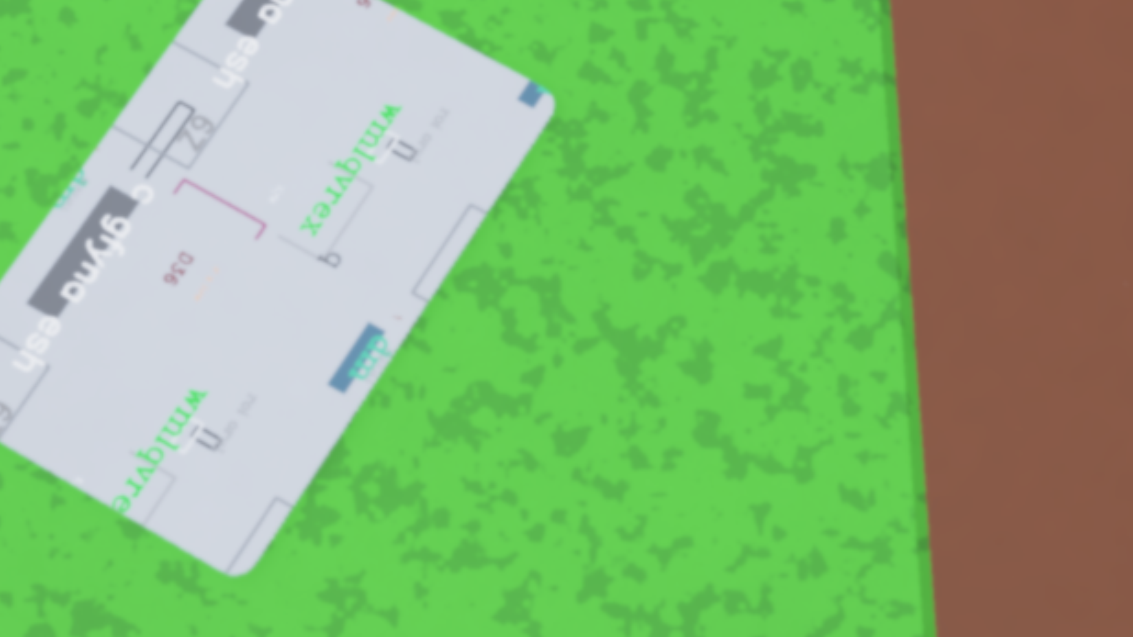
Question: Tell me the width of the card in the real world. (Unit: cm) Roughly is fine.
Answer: 5 centimeters

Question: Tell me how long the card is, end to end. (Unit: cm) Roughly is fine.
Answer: 9 centimeters

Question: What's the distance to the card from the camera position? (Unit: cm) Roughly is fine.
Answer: 47 centimeters

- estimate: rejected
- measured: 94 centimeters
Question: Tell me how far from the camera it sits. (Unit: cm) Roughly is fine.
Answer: 94 centimeters

